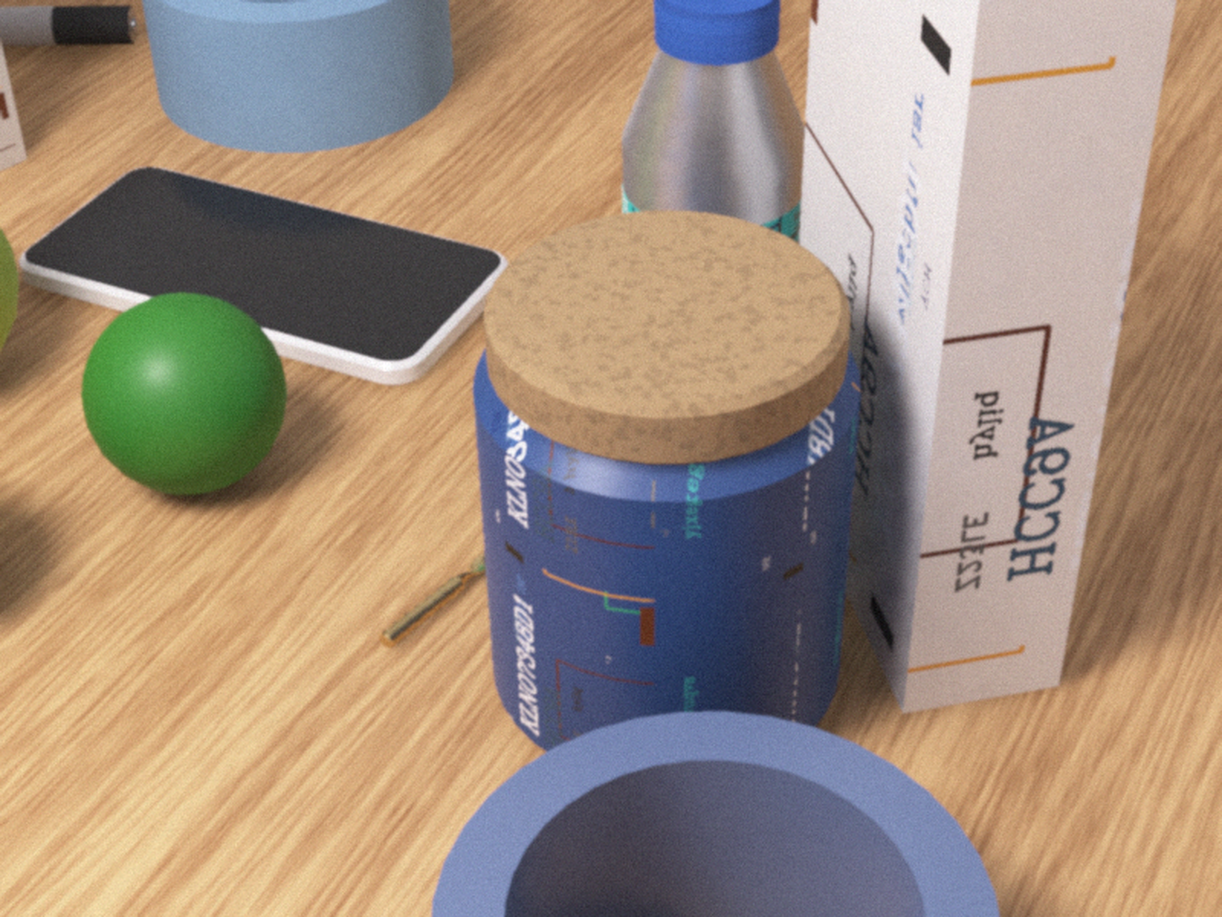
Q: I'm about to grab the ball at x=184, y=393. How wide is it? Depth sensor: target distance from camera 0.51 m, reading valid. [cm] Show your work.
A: Distance ≈ 51.0 cm (given)
Endpoints: (81, 394), (286, 394)
Size in the image = 286 - 81 = 205 px
Focal length ≈ 1990 px
Physical size = distance × size in the image / focal length = 51.0 × 205 / 1990 = 5.3 cm
